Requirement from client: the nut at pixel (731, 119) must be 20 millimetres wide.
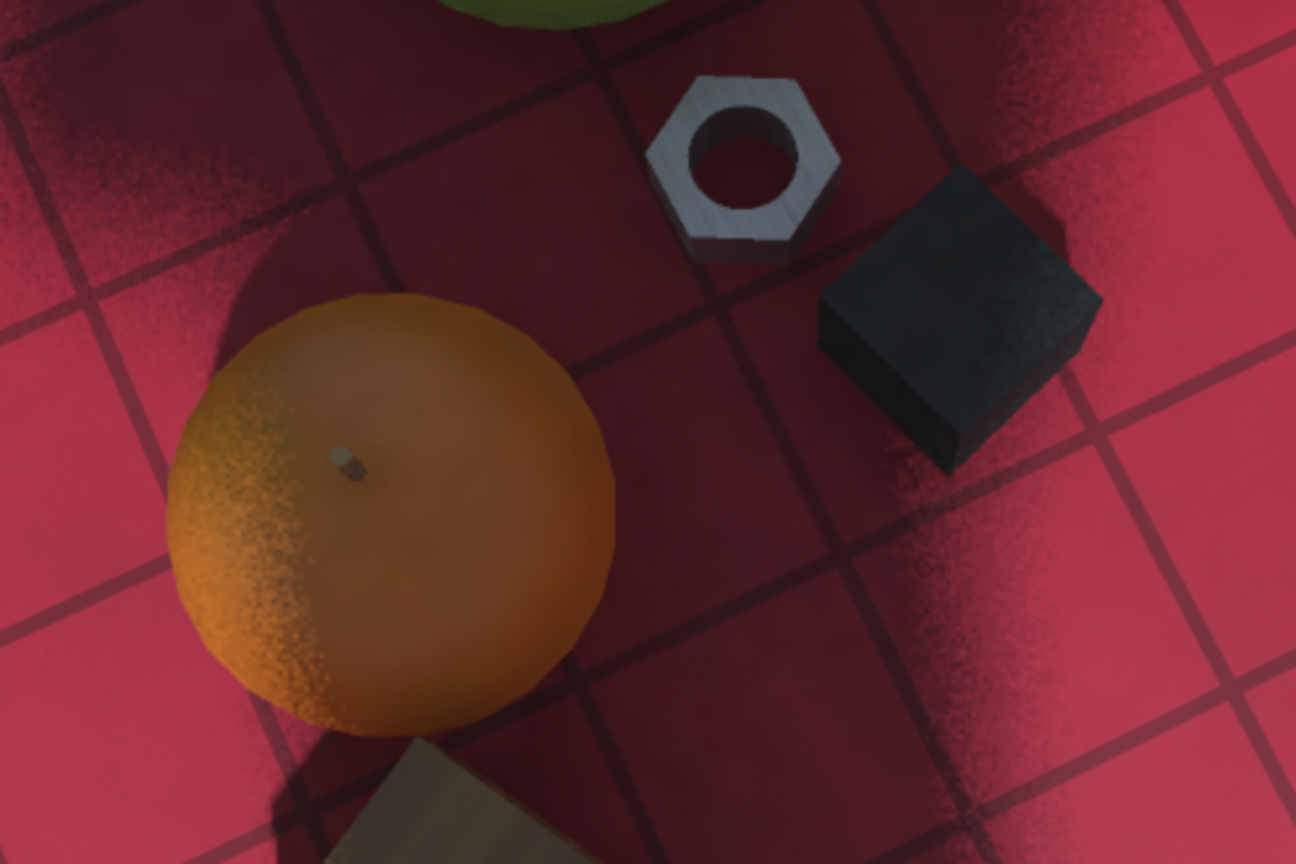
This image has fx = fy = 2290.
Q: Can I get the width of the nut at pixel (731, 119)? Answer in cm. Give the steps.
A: Depth ≈ 34.5 cm
Endpoints: (650, 167), (838, 174)
Size in pixels = √((838 − 650)² + (174 − 167)²) = 188 px
Physical size = depth × size in pixels / focal length = 34.5 × 188 / 2290 = 2.8 cm
